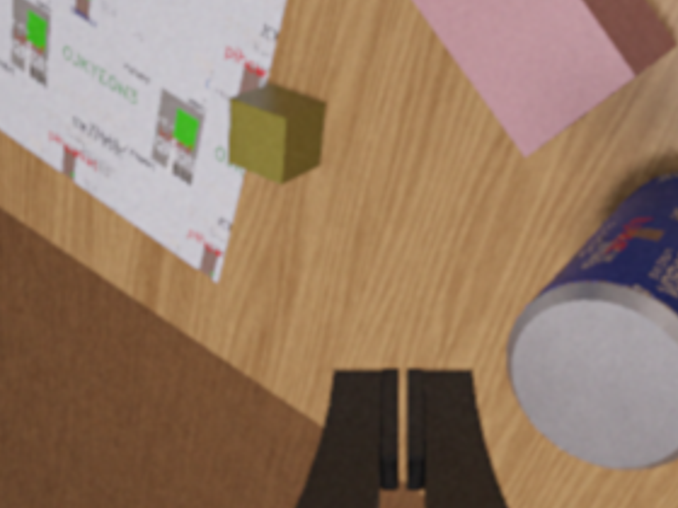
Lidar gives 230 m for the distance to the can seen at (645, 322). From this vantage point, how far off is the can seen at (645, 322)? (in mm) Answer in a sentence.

About 227 mm, going by the photo. Is 230 m a typo?

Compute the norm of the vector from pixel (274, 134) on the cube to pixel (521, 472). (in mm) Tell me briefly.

About 219 mm.

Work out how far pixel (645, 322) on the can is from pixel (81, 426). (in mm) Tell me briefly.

Approximately 2424 mm.

